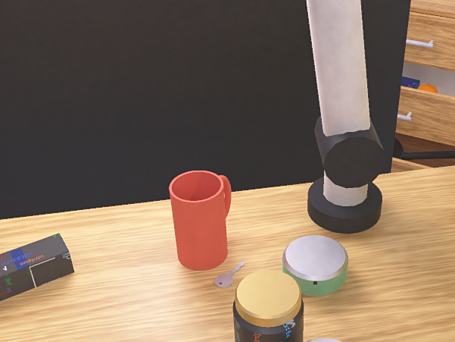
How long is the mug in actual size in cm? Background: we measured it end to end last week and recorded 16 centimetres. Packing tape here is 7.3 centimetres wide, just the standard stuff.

16

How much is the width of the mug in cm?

8.3

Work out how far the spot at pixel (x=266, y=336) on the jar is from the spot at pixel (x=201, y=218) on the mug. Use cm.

28.5

